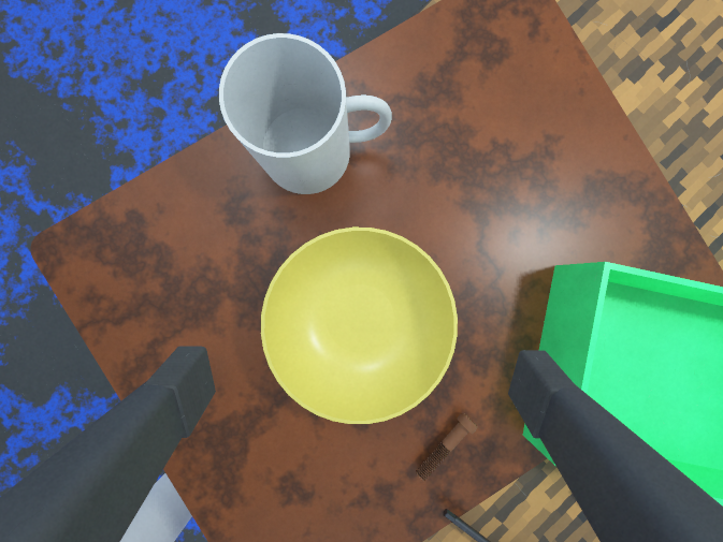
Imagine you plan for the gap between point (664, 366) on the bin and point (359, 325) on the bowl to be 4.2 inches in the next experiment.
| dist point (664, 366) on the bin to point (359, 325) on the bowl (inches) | 12.2 |
